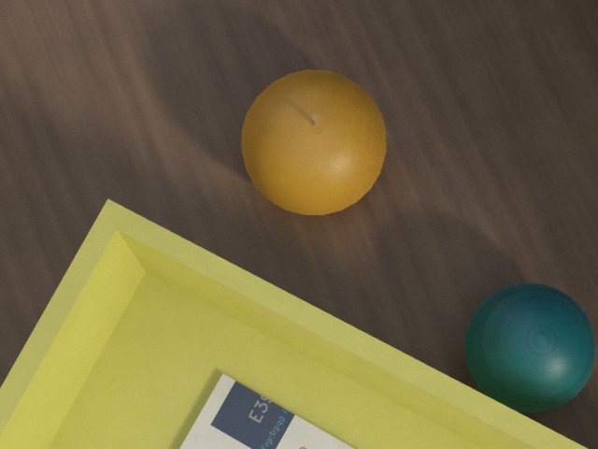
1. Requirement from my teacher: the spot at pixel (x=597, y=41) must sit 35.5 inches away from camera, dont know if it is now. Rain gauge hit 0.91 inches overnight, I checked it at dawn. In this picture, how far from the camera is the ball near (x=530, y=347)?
25.4 inches.
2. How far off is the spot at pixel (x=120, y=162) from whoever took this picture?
28.9 inches.
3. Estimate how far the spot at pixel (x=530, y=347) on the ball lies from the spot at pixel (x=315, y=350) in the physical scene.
4.2 inches.
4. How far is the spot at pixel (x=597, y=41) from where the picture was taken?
29.4 inches.
